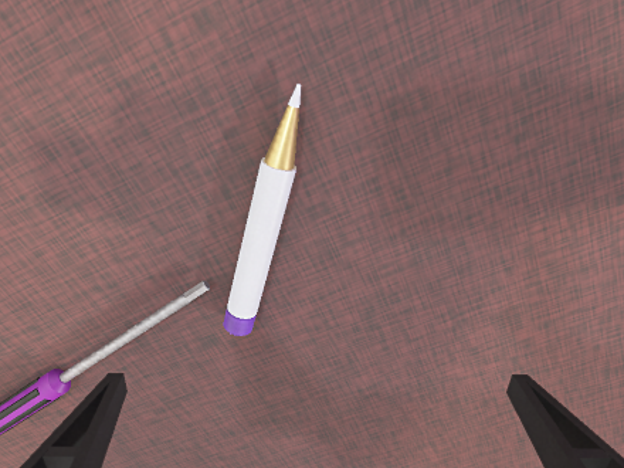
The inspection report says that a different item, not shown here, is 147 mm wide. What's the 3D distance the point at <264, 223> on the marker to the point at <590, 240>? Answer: I'd say 128 mm.
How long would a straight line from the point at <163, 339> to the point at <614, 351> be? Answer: Looks like 203 mm.
